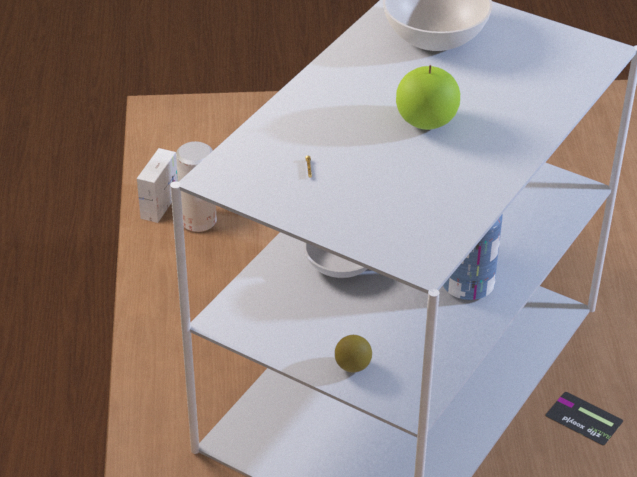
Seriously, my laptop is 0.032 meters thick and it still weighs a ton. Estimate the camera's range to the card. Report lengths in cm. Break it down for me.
Real size ≈ 8.4 cm
Endpoints: (554, 403), (613, 433)
Size in the image = sqrt((613 - 554)^2 + (433 - 403)^2) = 66 px
Focal length ≈ 1480 px
Depth = focal length * real size / size in the image = 1480 * 8.4 / 66 = 188.4 cm
